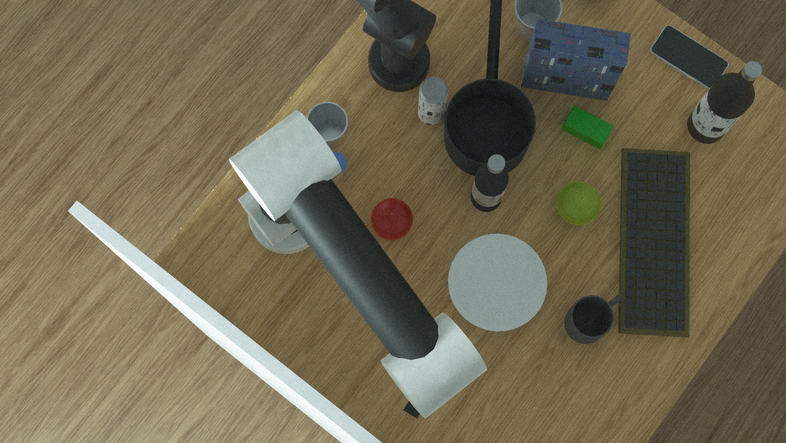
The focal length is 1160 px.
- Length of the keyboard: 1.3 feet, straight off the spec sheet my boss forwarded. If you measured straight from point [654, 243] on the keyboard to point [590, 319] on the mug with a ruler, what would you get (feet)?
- 0.7 feet.
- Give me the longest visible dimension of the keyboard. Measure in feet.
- 1.3 feet.
